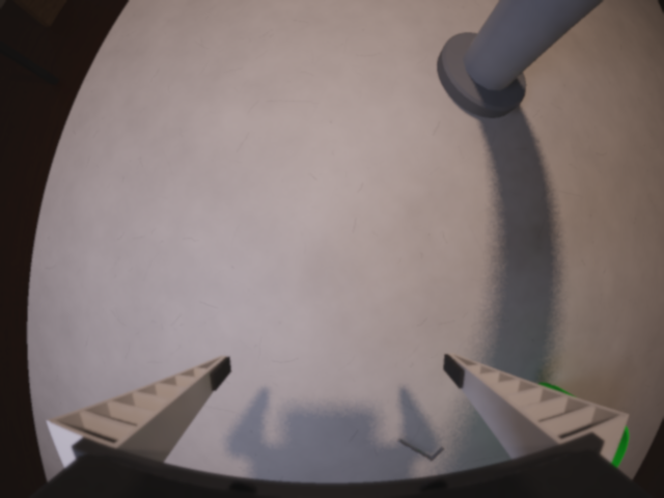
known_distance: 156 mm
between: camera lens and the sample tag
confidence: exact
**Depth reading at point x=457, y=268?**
246 mm

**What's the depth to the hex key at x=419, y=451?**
240 mm

